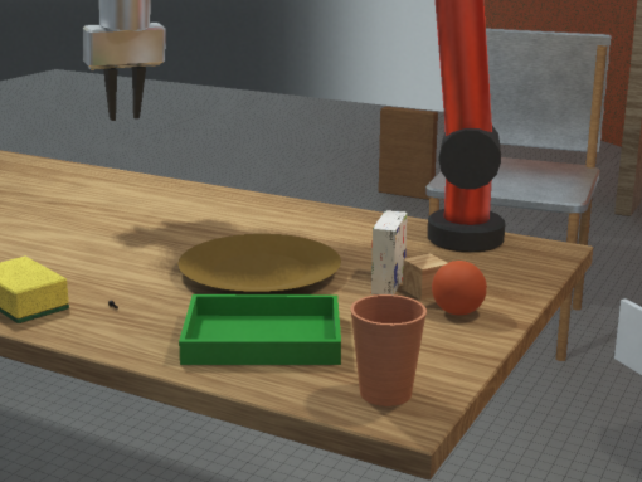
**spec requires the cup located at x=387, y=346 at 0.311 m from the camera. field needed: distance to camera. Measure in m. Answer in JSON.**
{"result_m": 0.965}

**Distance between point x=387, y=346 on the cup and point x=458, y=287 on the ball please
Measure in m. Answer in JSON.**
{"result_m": 0.236}

